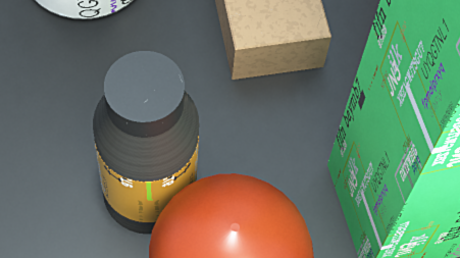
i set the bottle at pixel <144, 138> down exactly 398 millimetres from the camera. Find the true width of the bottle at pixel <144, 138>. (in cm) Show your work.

Distance = 39.8 cm, as given
Edges: (95, 142), (198, 142)
Apparent size = 198 - 95 = 103 px
Focal length ≈ 1020 px
True size = distance × apparent size / focal length = 39.8 × 103 / 1020 = 4.0 cm
